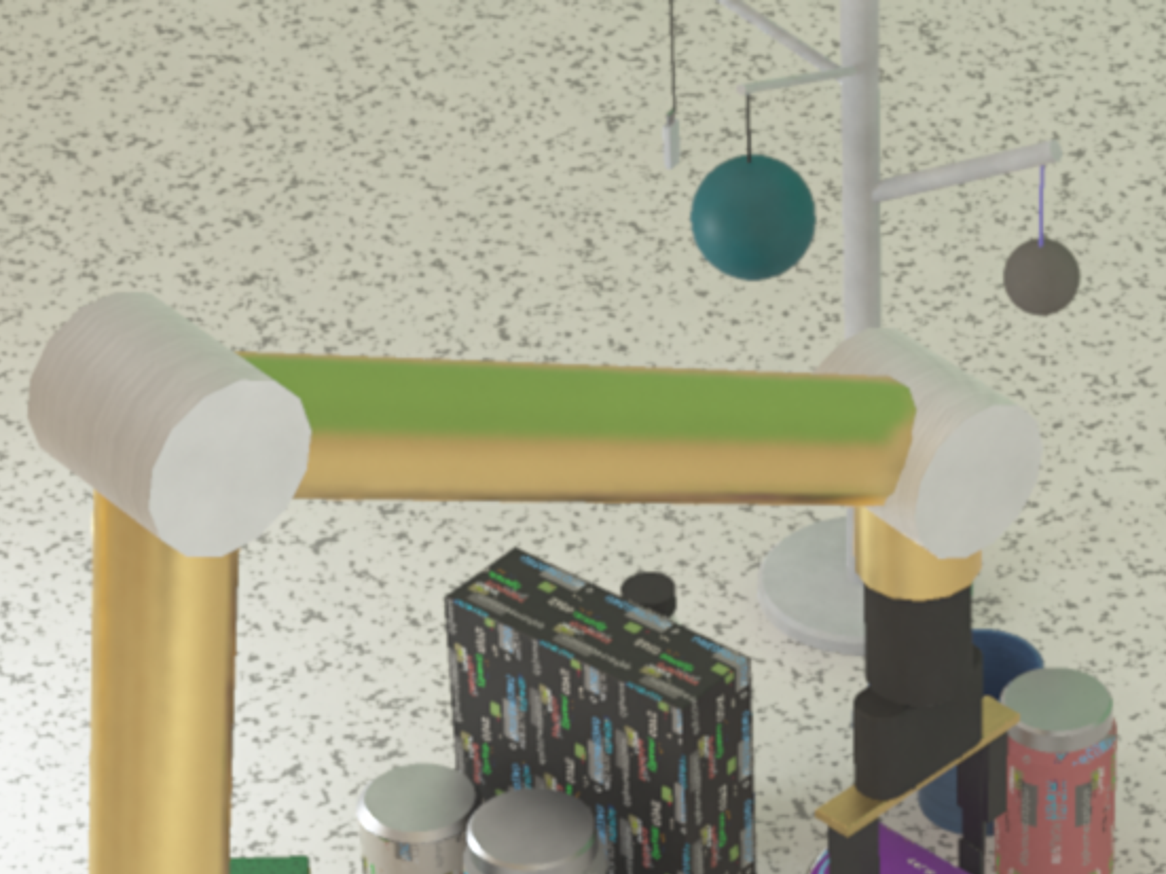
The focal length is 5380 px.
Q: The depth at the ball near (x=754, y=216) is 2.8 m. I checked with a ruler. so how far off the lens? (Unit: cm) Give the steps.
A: Depth = 280.0 cm, as given
There's nothing to calculate: the depth is 280.0 cm.
